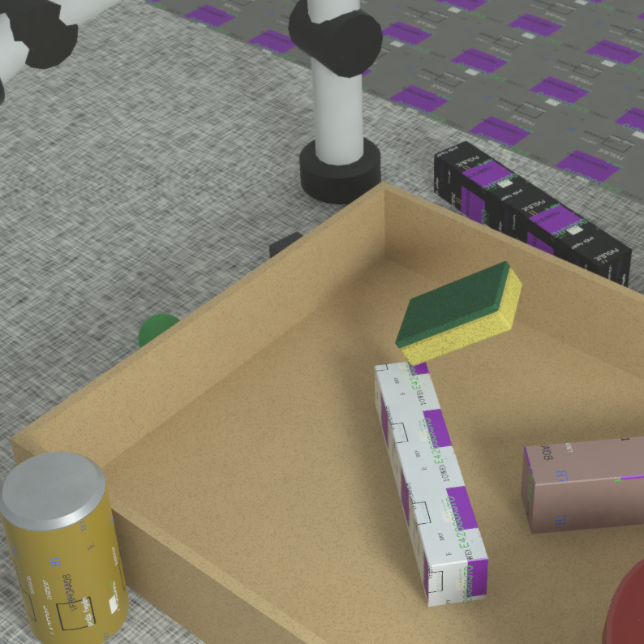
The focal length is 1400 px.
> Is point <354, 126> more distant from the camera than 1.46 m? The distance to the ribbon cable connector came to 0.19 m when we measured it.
No
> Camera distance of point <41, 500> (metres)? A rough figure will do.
0.84
